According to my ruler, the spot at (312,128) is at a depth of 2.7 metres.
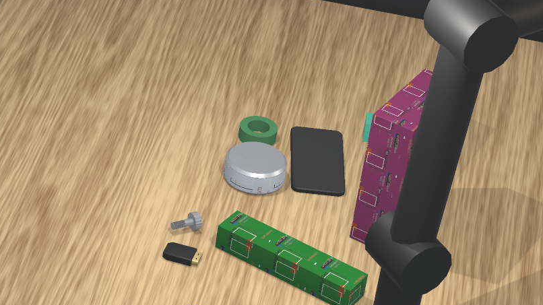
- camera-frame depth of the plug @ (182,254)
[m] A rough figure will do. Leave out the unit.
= 2.4
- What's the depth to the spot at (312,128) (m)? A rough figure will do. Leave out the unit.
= 2.7
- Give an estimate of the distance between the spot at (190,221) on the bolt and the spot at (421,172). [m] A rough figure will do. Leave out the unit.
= 0.4
